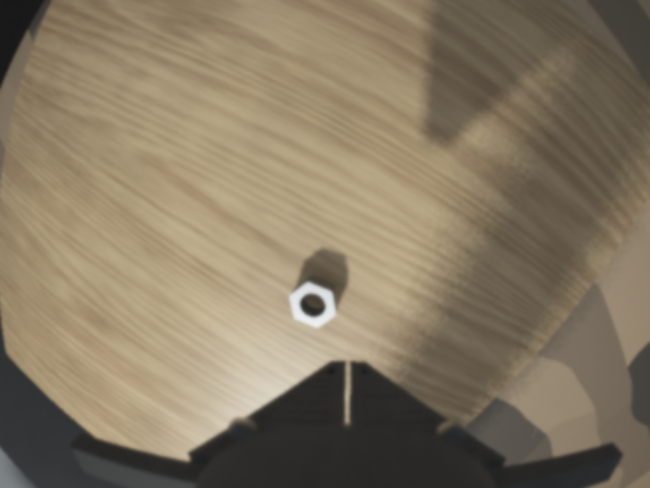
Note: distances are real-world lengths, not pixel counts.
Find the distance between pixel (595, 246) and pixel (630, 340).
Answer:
72 millimeters
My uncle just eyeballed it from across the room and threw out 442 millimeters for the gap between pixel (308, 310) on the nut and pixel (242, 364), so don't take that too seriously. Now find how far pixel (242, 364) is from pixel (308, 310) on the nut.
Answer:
57 millimeters
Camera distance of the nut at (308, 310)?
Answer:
155 millimeters
